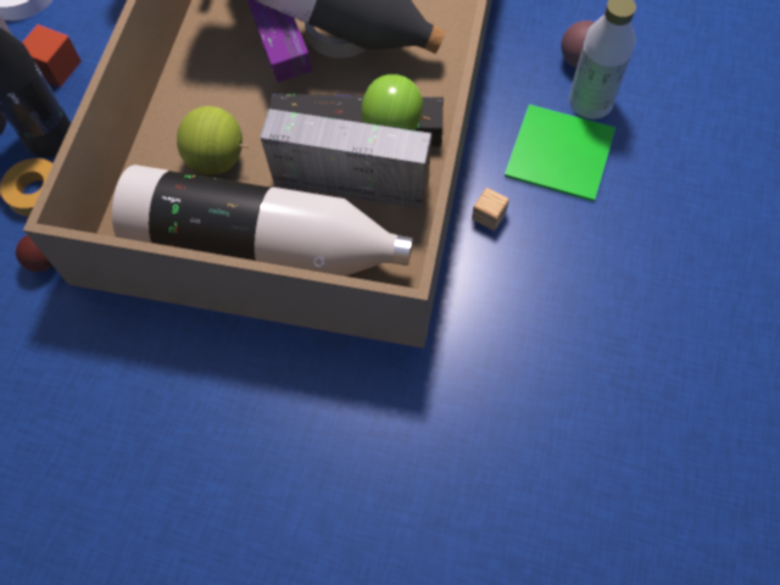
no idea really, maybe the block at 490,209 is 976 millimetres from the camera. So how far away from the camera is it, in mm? 899 millimetres
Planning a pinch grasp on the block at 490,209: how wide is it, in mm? 32 millimetres
